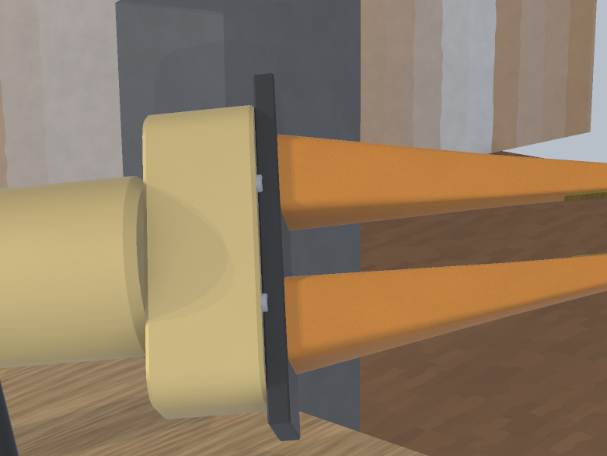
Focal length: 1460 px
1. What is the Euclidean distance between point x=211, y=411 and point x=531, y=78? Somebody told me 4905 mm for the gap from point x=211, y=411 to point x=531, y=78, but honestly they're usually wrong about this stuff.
It's about 5388 mm.
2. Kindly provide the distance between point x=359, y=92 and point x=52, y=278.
My estimate is 1979 mm.
